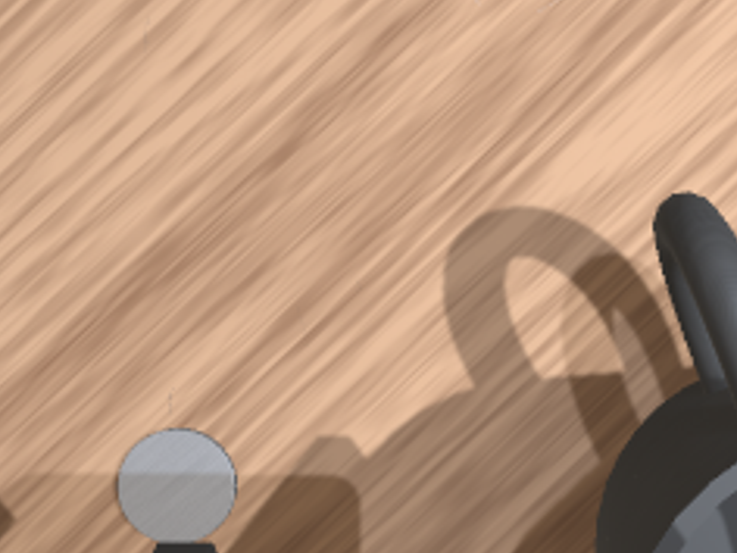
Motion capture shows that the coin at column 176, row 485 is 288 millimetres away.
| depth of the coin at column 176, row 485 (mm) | 288 |
